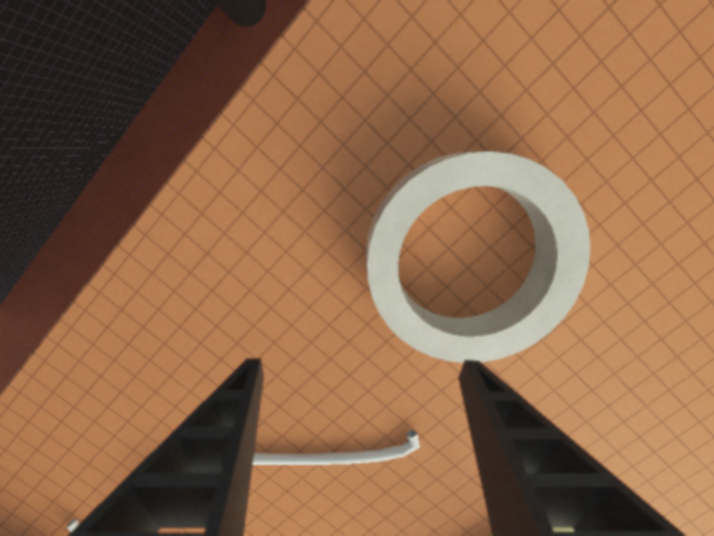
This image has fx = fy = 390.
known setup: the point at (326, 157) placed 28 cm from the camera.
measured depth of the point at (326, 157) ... 28 cm
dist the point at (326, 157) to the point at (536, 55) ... 15.2 cm
